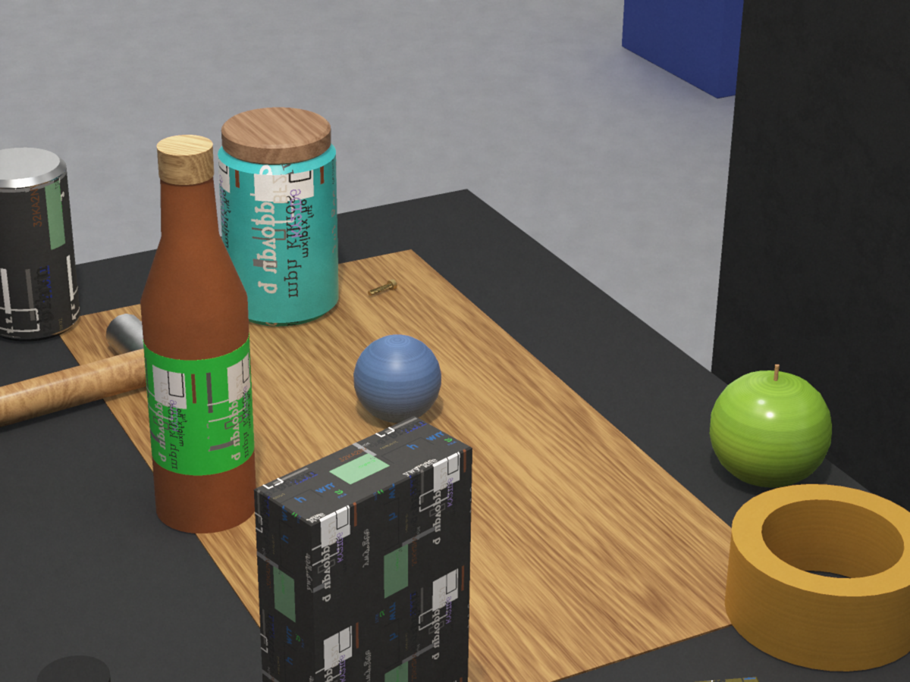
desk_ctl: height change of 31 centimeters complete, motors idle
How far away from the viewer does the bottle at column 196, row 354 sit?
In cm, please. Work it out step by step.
True size: about 5.9 cm
Endpoints: (142, 336), (248, 331)
Apparent size = sqrt((248 - 142)^2 + (336 - 331)^2) = 106 px
Focal length: about 1830 px
Depth = focal length * true size / apparent size = 1830 * 5.9 / 106 = 101.9 cm
